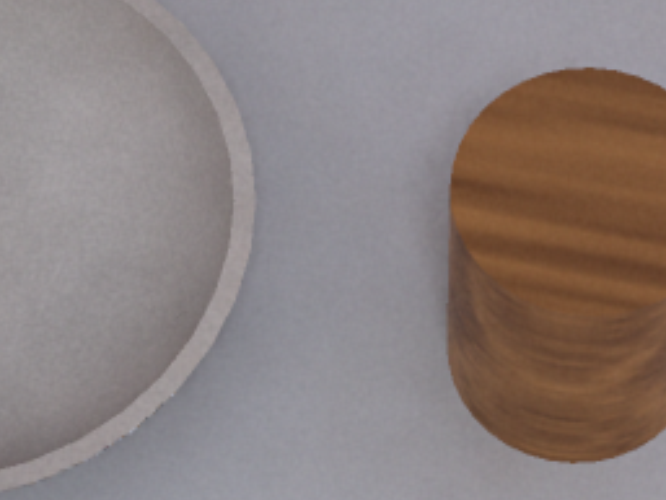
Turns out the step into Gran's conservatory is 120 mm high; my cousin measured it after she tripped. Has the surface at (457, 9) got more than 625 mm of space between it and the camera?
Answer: nope
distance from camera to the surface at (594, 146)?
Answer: about 426 mm
